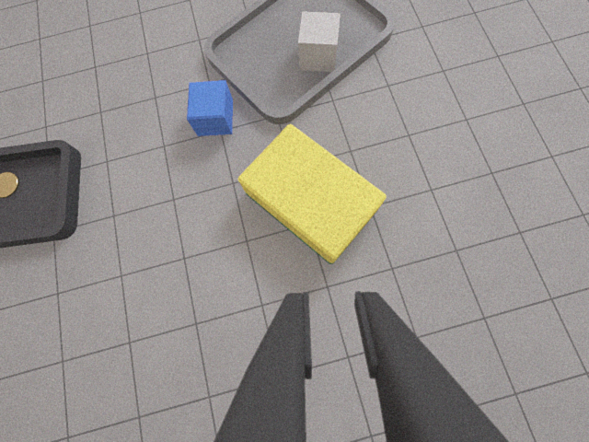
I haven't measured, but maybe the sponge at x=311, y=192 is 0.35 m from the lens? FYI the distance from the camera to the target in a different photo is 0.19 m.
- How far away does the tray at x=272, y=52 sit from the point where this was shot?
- Roughly 0.29 m.
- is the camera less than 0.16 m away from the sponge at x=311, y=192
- Nope.
